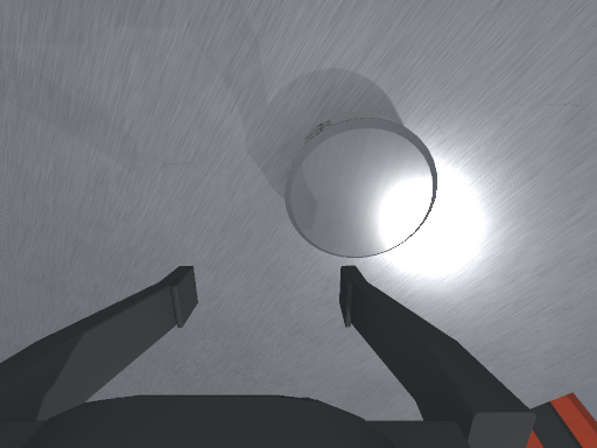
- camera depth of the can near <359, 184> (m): 0.142
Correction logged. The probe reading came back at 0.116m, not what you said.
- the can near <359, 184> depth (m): 0.116
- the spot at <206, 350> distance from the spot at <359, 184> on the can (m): 0.201
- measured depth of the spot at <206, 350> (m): 0.229
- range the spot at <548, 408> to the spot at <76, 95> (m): 1.83
